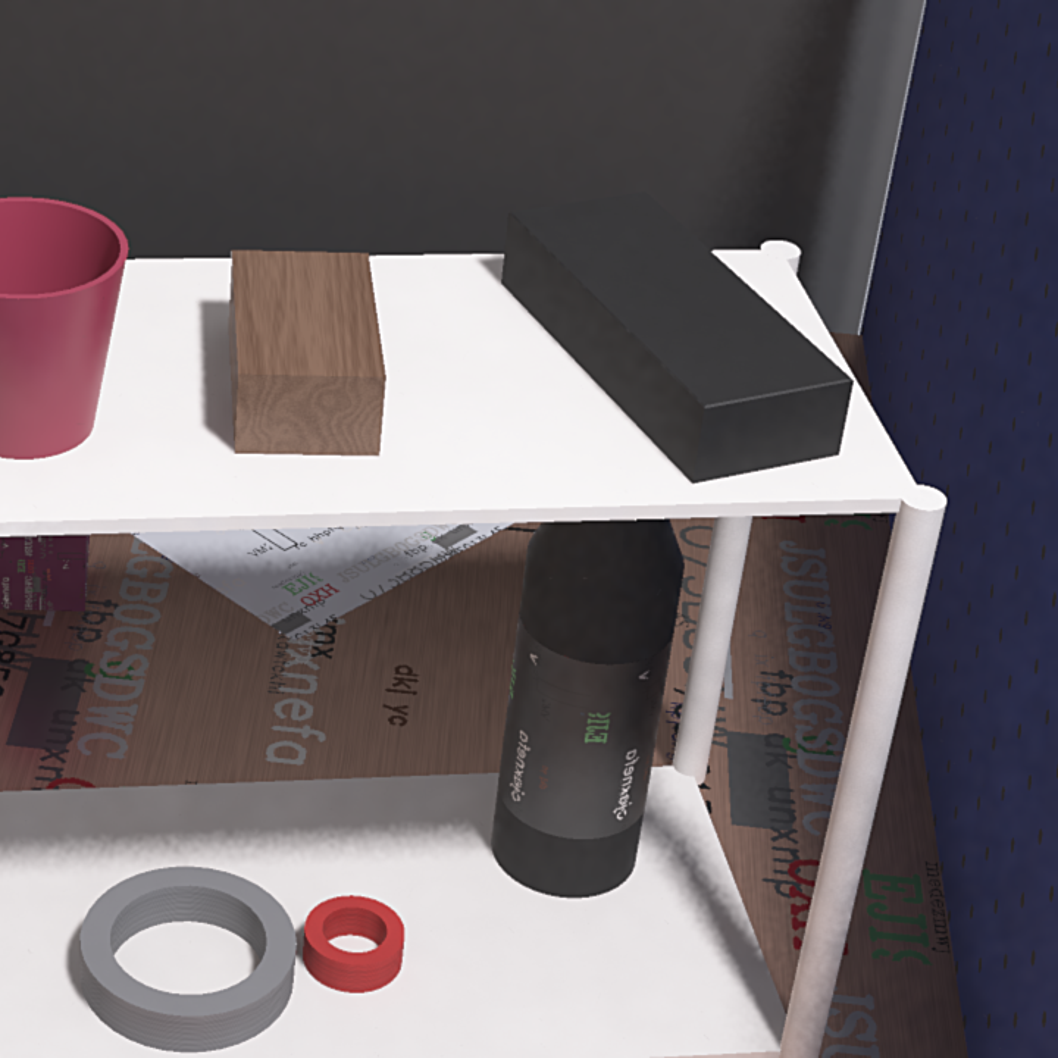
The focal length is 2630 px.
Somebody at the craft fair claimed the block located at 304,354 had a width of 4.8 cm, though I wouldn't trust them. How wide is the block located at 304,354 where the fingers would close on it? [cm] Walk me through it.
Depth ≈ 108.3 cm
Opposite edges: (229, 351), (382, 354)
Apparent span = √((382 − 229)² + (354 − 351)²) = 153 px
Real span = depth × apparent span / focal length = 108.3 × 153 / 2630 = 6.3 cm
